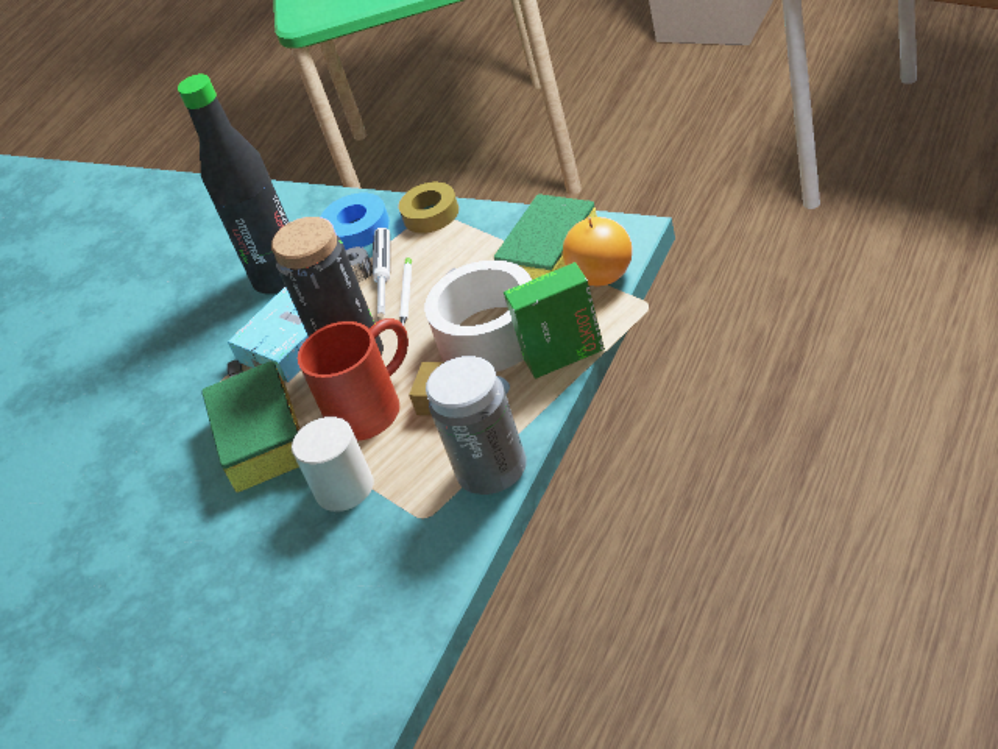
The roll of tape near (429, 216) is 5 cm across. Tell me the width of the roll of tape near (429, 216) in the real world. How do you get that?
Physical size = 5.0 cm, as given
There's nothing to calculate: the width is 5.0 cm.
